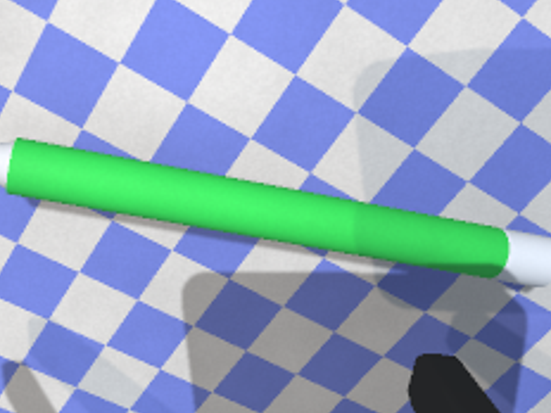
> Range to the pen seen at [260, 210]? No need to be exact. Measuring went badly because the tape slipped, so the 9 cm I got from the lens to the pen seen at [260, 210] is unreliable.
Maybe 12 cm.
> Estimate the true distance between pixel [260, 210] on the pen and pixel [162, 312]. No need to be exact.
My estimate is 4 cm.
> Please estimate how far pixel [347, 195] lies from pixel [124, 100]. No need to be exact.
The distance is about 5 cm.
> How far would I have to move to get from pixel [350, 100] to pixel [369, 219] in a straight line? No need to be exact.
It comes to 2 cm.
